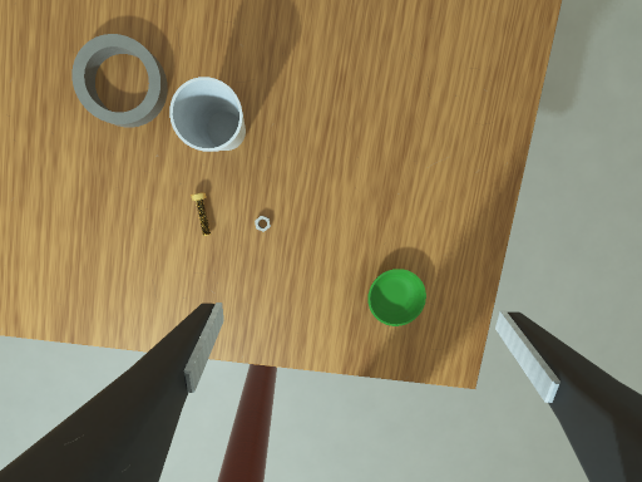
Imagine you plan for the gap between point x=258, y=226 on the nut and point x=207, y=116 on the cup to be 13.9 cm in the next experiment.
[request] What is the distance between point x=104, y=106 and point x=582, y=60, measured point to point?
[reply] 156.1 cm
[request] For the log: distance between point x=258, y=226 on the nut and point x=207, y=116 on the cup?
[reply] 15.4 cm
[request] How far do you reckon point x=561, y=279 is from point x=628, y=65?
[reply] 81.4 cm
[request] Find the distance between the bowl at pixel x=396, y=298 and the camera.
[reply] 52.4 cm
